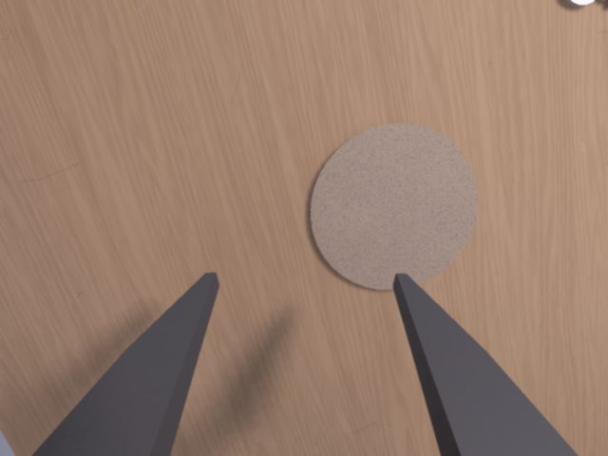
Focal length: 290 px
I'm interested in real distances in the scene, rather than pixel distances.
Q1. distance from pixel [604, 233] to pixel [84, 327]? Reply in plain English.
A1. Measured in 3D, the distance from pixel [604, 233] to pixel [84, 327] is 341 mm.

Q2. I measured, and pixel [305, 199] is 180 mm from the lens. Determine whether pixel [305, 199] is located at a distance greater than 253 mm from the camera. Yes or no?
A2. no

